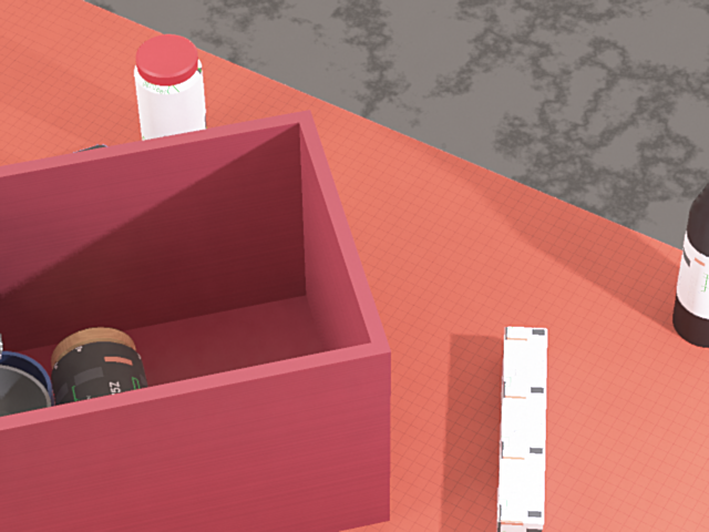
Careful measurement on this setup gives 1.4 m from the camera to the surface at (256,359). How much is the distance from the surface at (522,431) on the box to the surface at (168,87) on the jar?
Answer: 0.34 m
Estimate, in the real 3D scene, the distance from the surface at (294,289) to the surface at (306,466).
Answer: 0.2 m
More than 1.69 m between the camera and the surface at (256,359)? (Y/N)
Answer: N
